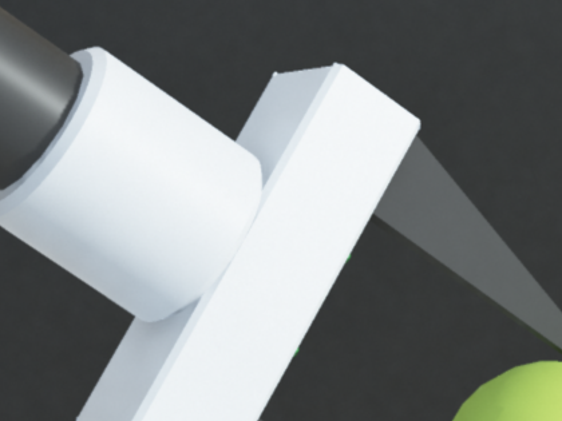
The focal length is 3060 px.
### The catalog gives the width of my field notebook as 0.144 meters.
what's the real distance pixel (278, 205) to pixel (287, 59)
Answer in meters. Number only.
0.147

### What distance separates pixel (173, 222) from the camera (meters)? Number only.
0.911

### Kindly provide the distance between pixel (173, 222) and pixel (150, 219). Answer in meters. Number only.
0.007

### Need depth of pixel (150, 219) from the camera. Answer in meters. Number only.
0.909

